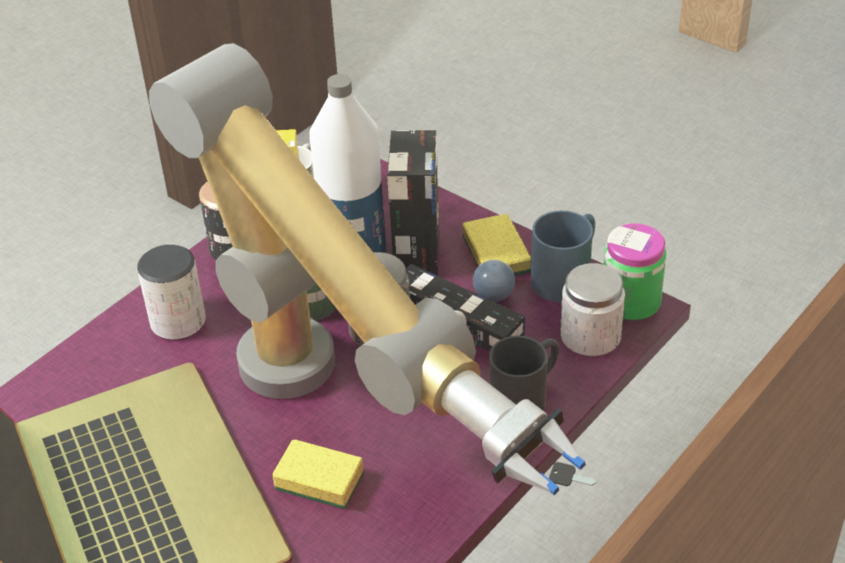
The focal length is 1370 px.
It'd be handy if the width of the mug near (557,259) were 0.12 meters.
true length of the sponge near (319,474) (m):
0.1
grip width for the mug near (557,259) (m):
0.08
